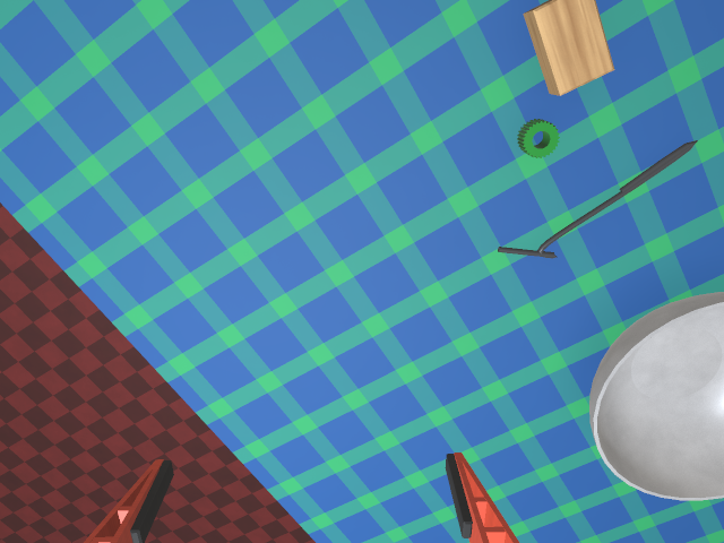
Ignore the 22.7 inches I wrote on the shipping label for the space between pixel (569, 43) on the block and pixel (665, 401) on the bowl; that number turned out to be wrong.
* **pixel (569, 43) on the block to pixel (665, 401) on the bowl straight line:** 13.2 inches
